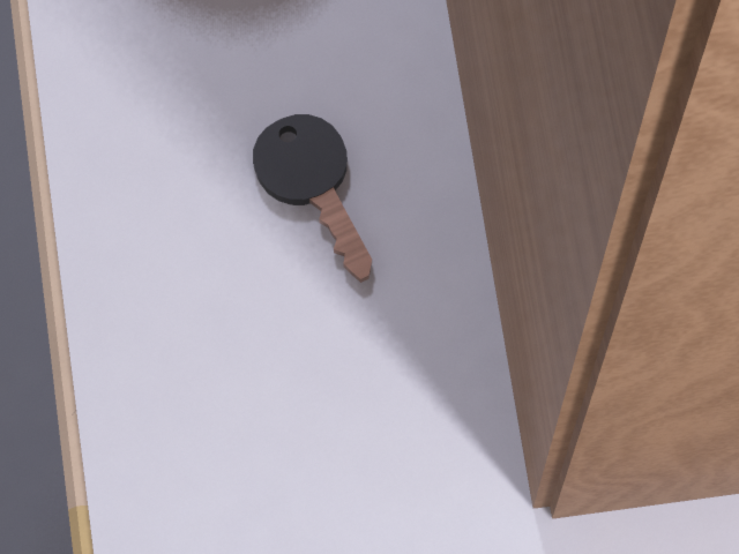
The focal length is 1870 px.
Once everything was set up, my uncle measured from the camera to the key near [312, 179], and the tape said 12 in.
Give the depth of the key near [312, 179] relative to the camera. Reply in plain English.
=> The camera is separated from the key near [312, 179] by 12 in.
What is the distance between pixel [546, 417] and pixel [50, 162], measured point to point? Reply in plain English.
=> Taking depth into account, pixel [546, 417] and pixel [50, 162] are 4 in apart.
